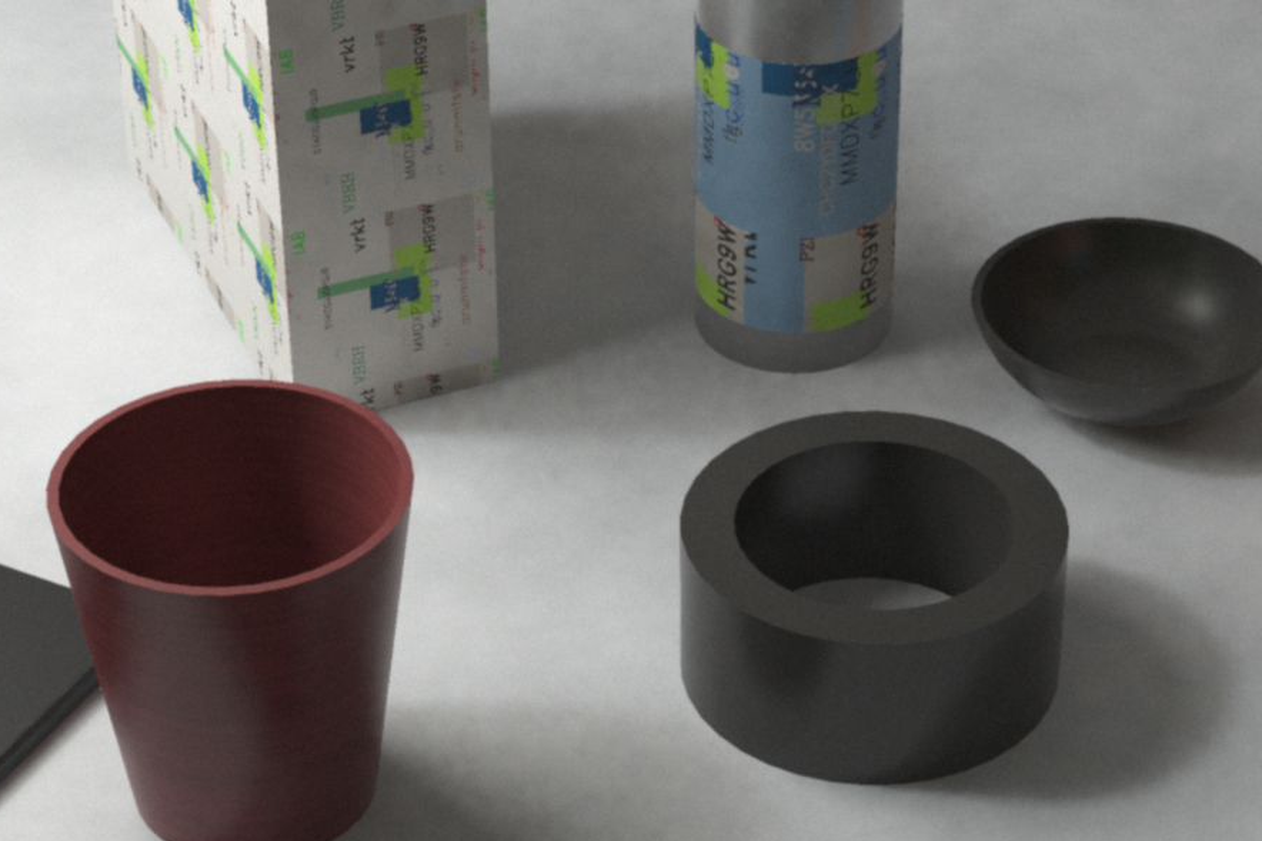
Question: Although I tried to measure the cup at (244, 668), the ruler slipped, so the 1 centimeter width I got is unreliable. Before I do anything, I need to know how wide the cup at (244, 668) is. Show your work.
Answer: Depth ≈ 101.6 cm
Opposite edges: (94, 663), (402, 571)
Size in the image = √((402 − 94)² + (663 − 571)²) = 321 px
Focal length ≈ 4060 px
Actual size = depth × size in the image / focal length = 101.6 × 321 / 4060 = 8.0 cm
